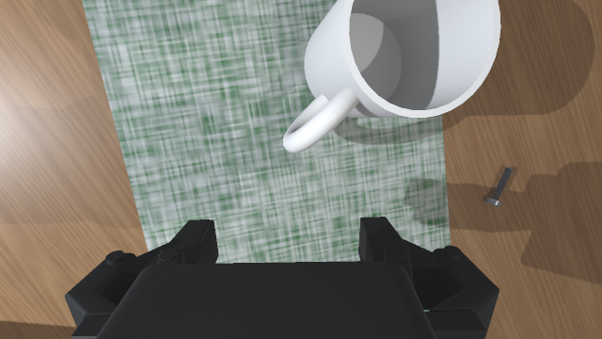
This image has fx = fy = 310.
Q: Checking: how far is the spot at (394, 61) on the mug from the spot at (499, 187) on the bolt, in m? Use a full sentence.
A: Measured in 3D, the distance from the spot at (394, 61) on the mug to the spot at (499, 187) on the bolt is 0.12 metres.
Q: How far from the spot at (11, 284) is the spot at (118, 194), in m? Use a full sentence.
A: Taking depth into account, the spot at (118, 194) and the spot at (11, 284) are 0.084 metres apart.
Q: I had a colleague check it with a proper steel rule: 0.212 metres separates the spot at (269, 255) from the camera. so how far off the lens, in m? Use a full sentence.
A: Along the camera's viewing axis, the spot at (269, 255) is 0.212 metres out.
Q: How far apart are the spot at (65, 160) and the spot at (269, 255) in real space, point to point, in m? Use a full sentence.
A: The spot at (65, 160) and the spot at (269, 255) are 0.136 metres apart.
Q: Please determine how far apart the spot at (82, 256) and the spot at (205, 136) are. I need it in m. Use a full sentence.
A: The vector from the spot at (82, 256) to the spot at (205, 136) has a length of 0.107 metres.
